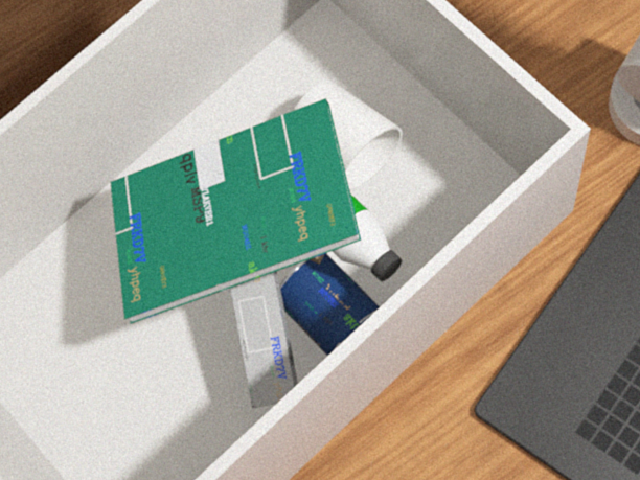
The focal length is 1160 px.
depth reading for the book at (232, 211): 1.133 m
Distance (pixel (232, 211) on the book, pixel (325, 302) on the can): 0.134 m
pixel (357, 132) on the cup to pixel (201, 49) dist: 0.197 m
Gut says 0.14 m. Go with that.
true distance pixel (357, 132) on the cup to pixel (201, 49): 0.197 m
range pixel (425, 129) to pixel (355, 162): 0.088 m
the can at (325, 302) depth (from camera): 1.173 m
